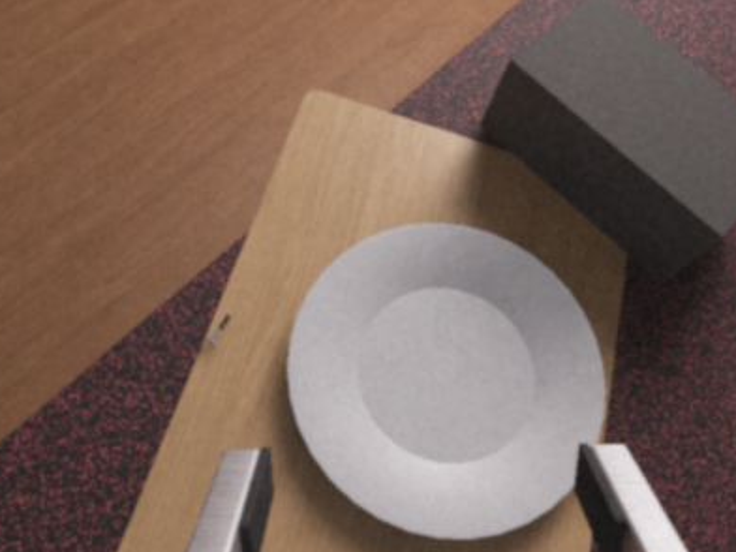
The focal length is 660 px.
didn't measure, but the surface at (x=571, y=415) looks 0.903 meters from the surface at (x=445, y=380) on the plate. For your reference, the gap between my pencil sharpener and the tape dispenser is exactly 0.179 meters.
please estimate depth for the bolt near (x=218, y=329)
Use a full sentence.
The range from the camera to the bolt near (x=218, y=329) is 0.467 meters.
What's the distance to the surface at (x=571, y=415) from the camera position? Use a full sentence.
The distance between the lens and the surface at (x=571, y=415) is 0.467 meters.
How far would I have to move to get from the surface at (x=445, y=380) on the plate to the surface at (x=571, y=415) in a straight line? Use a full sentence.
Measured in 3D, the distance from the surface at (x=445, y=380) on the plate to the surface at (x=571, y=415) is 0.094 meters.
